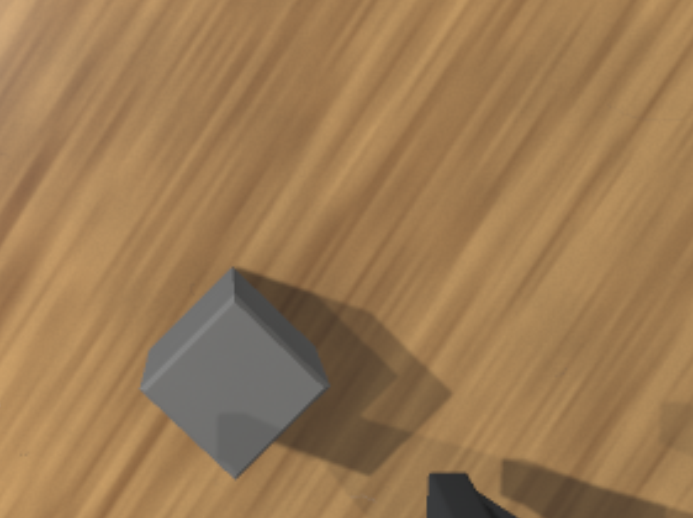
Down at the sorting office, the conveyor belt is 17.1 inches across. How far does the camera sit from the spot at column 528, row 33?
The distance from the camera to the spot at column 528, row 33 is 8.9 inches.
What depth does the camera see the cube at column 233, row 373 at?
Seen from the camera, the cube at column 233, row 373 lies at a depth of 7.8 inches.
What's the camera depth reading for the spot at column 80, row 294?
The camera sees the spot at column 80, row 294 at a depth of 8.7 inches.
